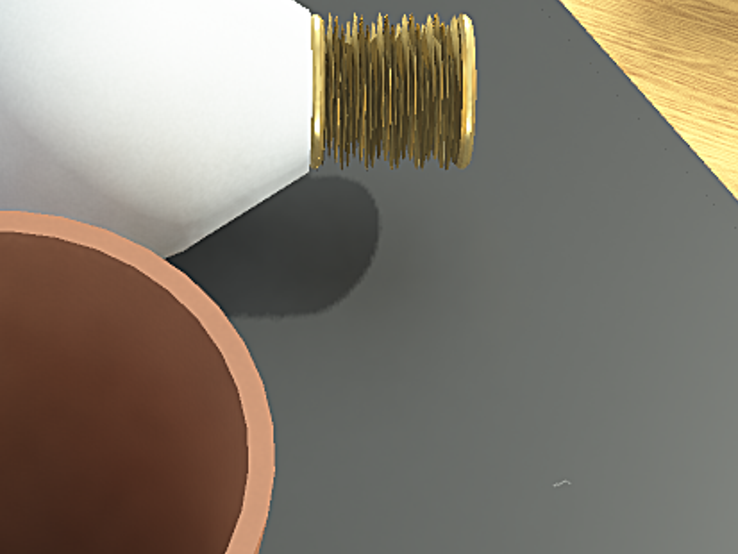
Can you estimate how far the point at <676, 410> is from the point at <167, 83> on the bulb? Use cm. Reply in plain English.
About 10cm, straight-line.
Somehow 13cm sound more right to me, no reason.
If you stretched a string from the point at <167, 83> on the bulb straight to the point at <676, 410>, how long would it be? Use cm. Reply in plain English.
Somewhere around 10cm.
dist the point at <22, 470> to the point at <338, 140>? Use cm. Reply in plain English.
It comes to 9cm.
